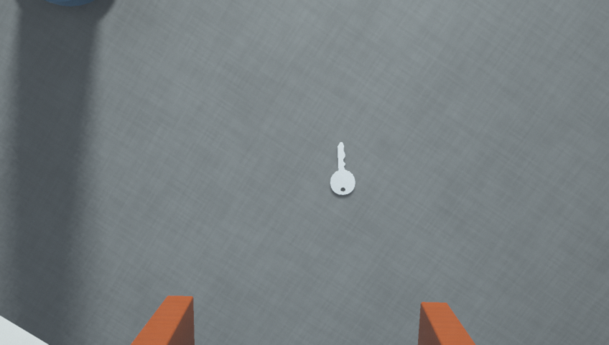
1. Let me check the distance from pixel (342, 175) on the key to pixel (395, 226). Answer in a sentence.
The Euclidean distance from pixel (342, 175) on the key to pixel (395, 226) measures 6.1 centimetres.
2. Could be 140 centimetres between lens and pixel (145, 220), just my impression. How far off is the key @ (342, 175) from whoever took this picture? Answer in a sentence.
The range from the camera to the key @ (342, 175) is 38 centimetres.
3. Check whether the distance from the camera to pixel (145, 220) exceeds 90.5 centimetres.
No
